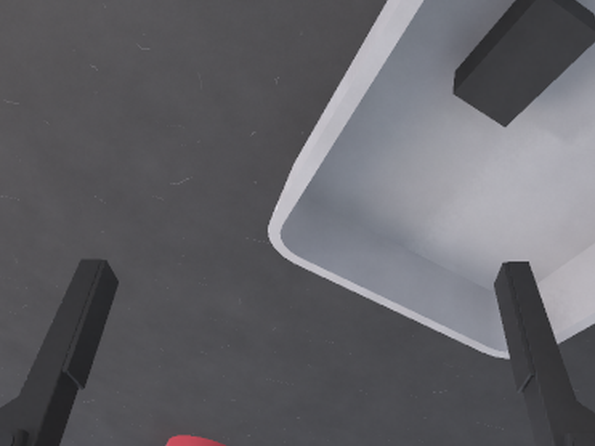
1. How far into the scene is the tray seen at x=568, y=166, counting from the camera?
Approx. 0.201 m.
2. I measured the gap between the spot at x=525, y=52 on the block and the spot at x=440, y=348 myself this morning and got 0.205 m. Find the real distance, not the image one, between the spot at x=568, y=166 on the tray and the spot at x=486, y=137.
Approx. 0.035 m.
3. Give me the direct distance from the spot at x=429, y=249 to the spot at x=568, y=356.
Approx. 0.116 m.
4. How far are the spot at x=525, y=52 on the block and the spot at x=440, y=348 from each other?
0.205 m.
